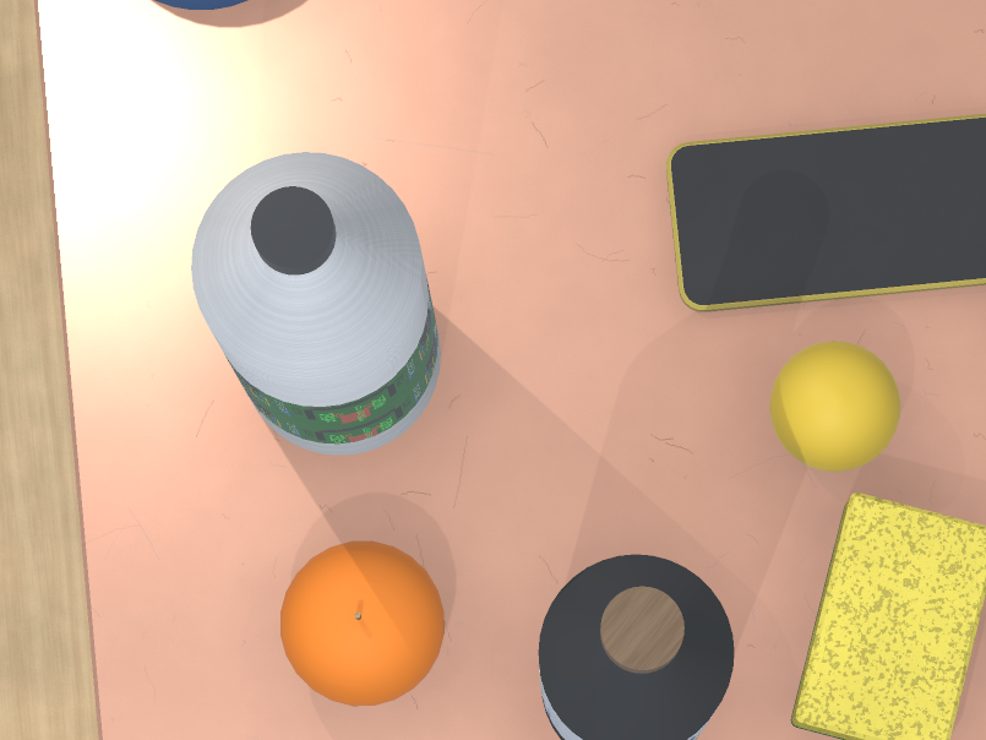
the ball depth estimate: 1.63 m
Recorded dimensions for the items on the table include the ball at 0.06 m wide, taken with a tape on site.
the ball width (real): 0.06 m
